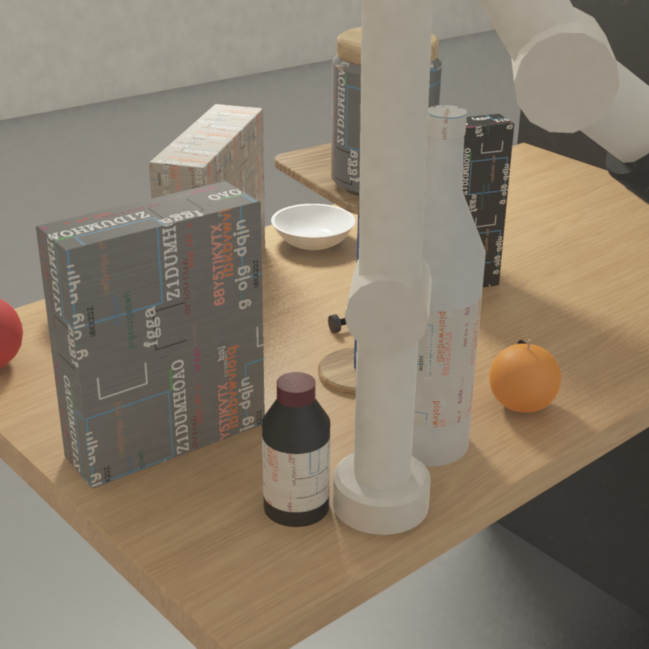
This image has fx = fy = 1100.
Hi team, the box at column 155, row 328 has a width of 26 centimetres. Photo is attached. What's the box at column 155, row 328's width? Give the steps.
Actual size ≈ 26.0 cm (from the question)
No estimate is needed, so the answer is 26.0 cm.
